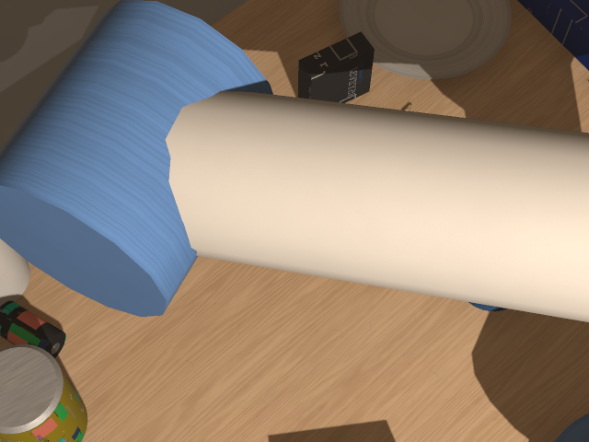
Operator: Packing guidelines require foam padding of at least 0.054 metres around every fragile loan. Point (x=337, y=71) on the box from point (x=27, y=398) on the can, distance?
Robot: 0.437 metres.
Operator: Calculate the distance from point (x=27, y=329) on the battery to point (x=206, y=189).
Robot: 0.485 metres.
